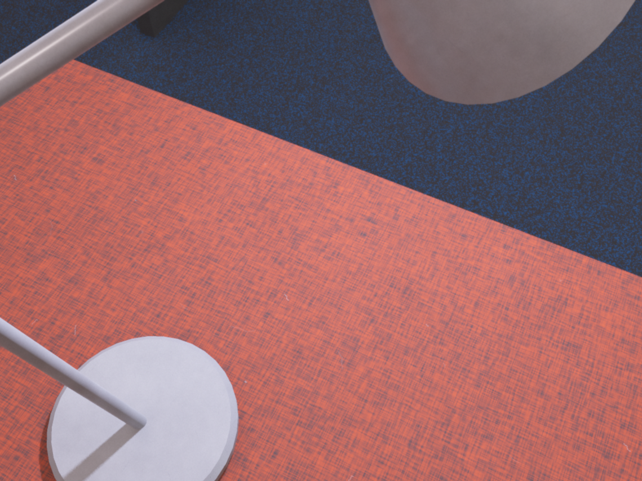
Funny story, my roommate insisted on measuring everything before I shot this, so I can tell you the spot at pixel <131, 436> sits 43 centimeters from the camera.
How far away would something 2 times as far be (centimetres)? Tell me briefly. Going by the figure you gave, it's 86 centimeters.
